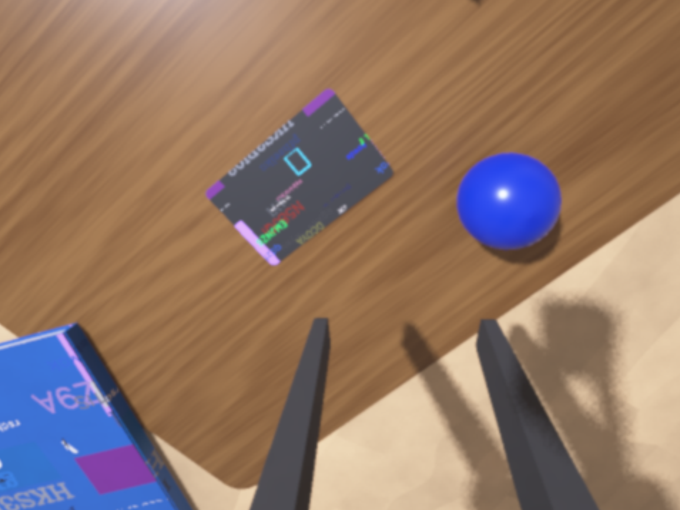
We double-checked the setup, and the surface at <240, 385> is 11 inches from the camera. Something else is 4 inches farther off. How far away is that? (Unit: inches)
Going by the figure you gave, it's 15 inches.
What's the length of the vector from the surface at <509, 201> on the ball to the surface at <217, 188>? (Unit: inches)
6.7 inches
